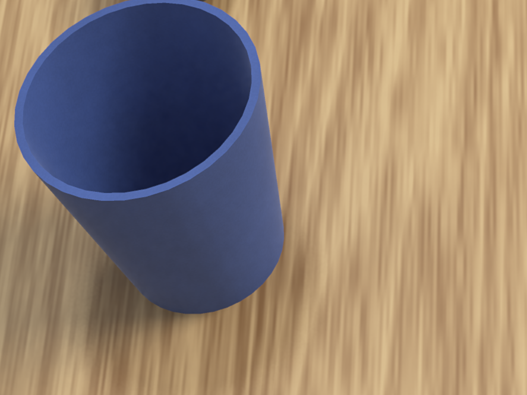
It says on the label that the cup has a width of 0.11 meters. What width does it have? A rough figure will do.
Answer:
0.11 meters
